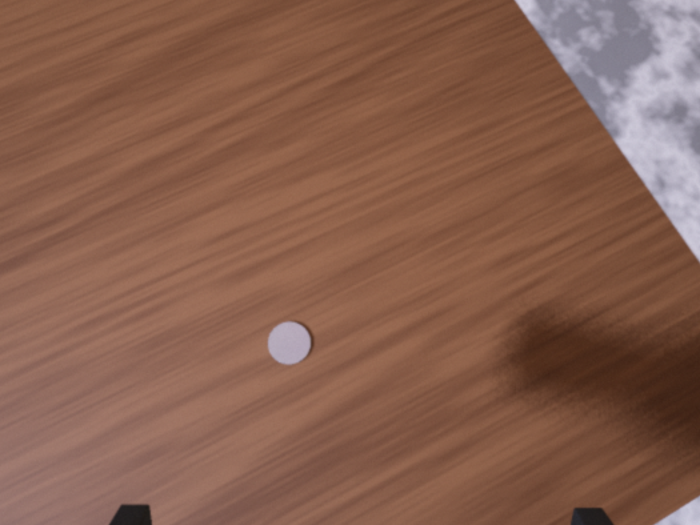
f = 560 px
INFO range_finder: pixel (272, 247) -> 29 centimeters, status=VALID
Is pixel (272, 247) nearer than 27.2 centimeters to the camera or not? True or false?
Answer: False
